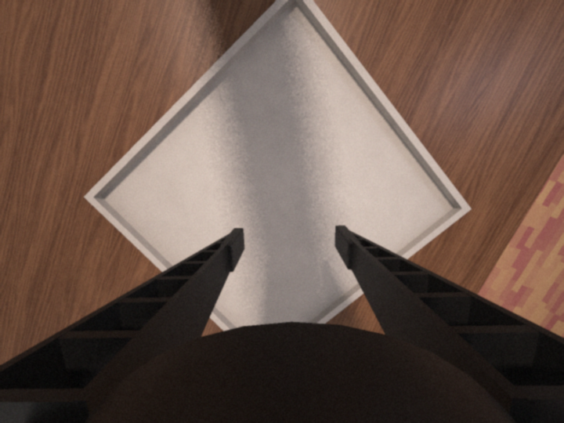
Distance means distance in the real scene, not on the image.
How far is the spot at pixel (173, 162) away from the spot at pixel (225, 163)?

5.5 cm

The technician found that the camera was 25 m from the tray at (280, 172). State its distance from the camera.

Roughly 25.4 cm. The 25 m figure must have the wrong number or unit.

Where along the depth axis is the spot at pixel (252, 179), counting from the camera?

25.5 cm

